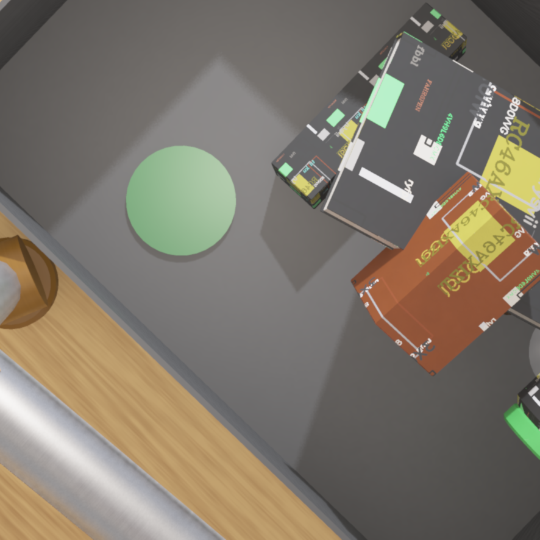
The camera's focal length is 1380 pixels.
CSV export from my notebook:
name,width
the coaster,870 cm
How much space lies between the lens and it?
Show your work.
870 cm can't be right, so I'll go by the picture.
Actual size ≈ 9.2 cm
Edge pixels: (126, 200), (235, 200)
Size in pixels = 235 - 126 = 109 px
Depth = focal length * actual size / size in pixels = 1380 * 9.2 / 109 = 116.5 cm
